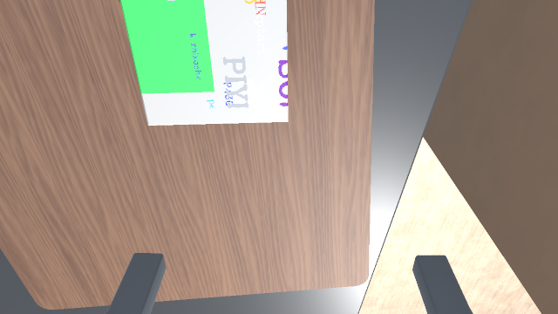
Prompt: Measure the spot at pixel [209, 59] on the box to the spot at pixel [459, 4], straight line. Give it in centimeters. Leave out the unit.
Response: 14.1

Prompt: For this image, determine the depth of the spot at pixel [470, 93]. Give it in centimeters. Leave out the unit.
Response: 76.4

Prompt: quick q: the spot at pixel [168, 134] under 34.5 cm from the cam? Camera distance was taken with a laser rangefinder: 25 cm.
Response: Yes.

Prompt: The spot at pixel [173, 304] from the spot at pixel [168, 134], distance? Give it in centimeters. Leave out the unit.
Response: 16.6

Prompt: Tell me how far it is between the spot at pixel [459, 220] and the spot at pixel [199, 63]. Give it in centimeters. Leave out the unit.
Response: 141.6

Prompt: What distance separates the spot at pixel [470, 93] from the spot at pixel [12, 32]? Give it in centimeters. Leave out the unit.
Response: 75

